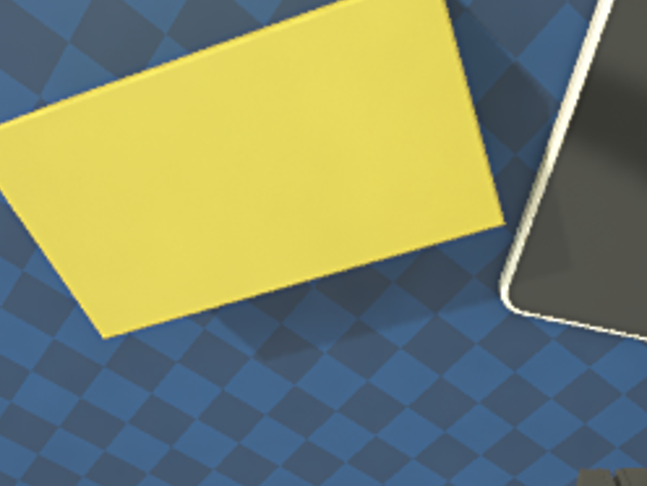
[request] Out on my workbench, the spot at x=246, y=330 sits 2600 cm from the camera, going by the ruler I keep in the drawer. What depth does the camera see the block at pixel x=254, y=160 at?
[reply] 15.2 cm.
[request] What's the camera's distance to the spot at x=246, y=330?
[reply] 2600 cm can't be right. It looks like about 23.1 cm.
